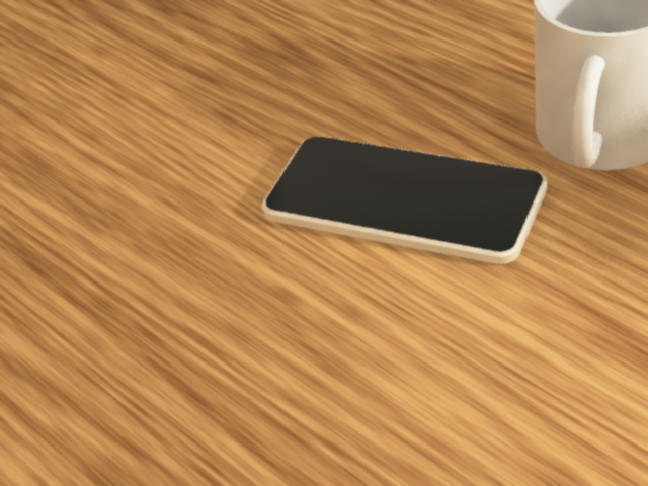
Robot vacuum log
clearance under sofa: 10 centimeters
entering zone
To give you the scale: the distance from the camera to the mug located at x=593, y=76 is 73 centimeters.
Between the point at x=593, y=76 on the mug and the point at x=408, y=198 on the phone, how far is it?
14 centimeters

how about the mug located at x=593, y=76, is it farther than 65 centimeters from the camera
Yep

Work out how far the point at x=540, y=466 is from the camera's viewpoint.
64 centimeters

